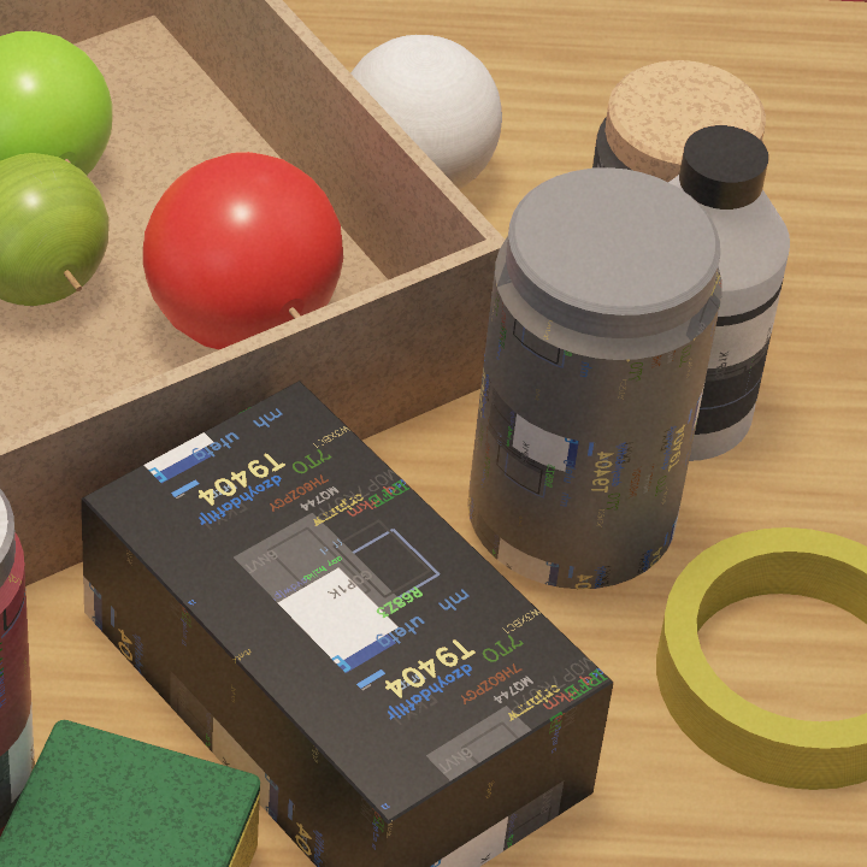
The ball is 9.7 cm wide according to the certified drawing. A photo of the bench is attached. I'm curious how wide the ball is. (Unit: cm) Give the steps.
Real span ≈ 9.7 cm (from the question)
So the width is 9.7 cm.
